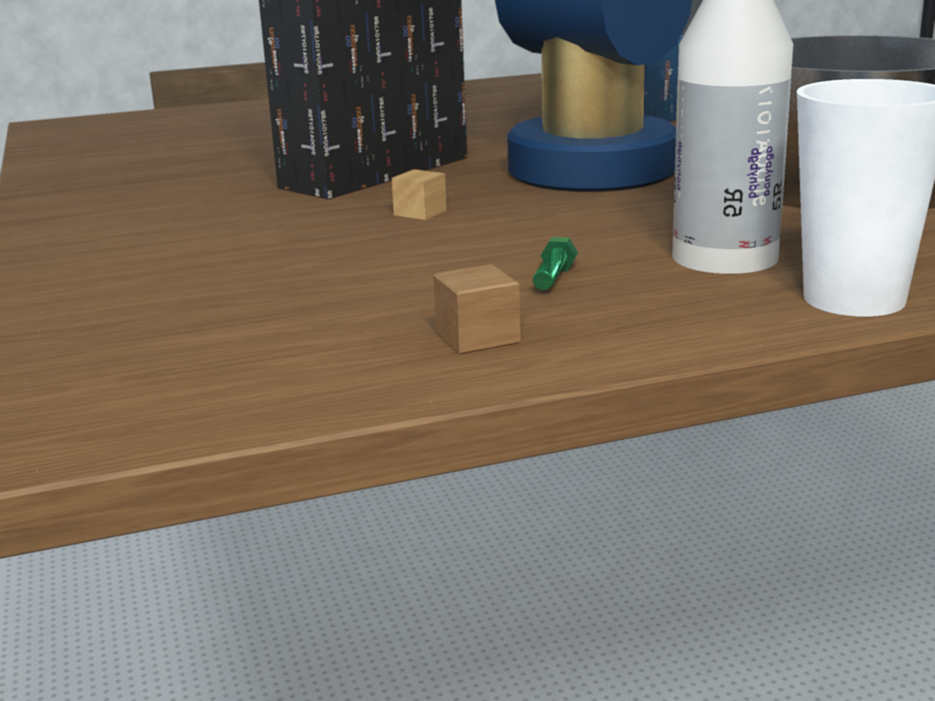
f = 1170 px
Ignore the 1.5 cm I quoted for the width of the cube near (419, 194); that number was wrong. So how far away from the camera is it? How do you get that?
True size ≈ 3.7 cm
Opposite edges: (393, 195), (445, 193)
Size in pixels = √((445 - 393)² + (195 - 193)²) = 52 px
Depth = focal length · true size / size in pixels = 1170 · 3.7 / 52 = 83.2 cm
